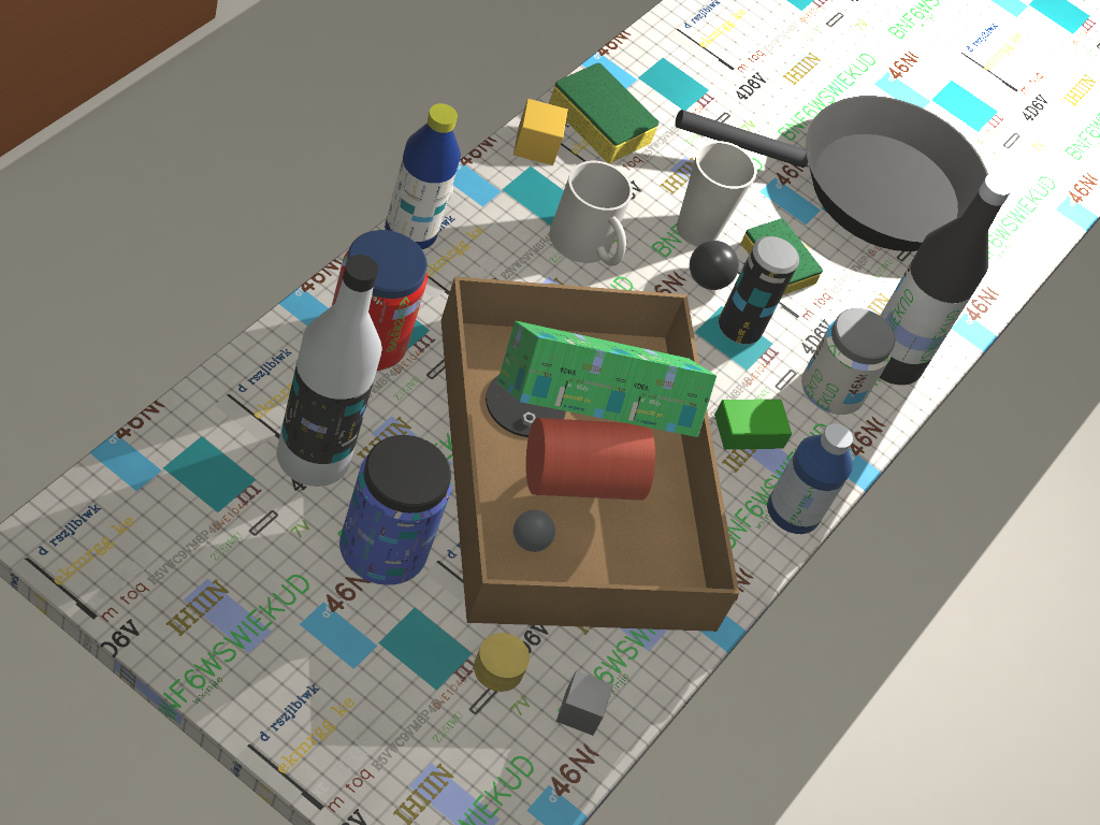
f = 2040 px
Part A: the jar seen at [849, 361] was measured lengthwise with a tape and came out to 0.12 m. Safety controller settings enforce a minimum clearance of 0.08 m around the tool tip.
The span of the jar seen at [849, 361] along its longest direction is 0.12 m.
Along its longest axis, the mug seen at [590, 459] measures 0.13 m.
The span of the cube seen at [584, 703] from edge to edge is 0.04 m.
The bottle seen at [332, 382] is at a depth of 1.92 m.
